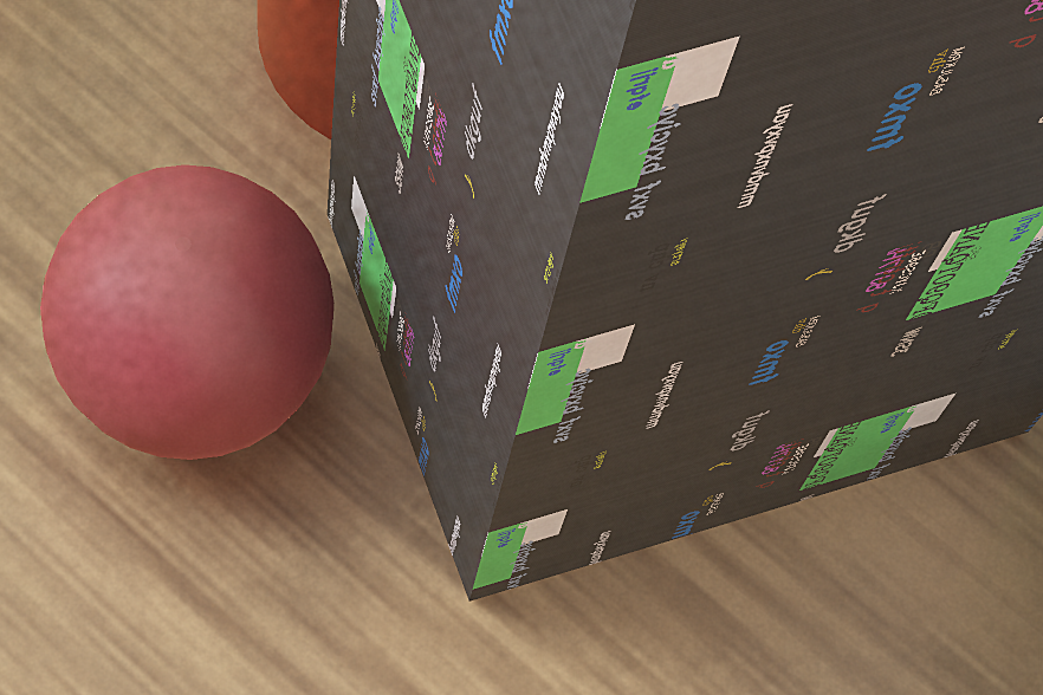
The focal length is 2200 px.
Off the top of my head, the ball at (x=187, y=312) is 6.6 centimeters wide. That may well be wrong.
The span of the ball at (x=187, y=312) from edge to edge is 3.8 centimeters.
